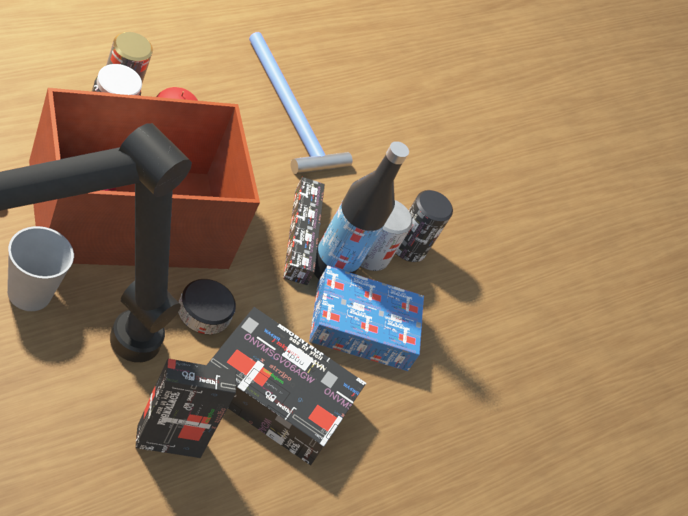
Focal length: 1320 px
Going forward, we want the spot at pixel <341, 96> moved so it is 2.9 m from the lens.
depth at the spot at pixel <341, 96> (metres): 2.45
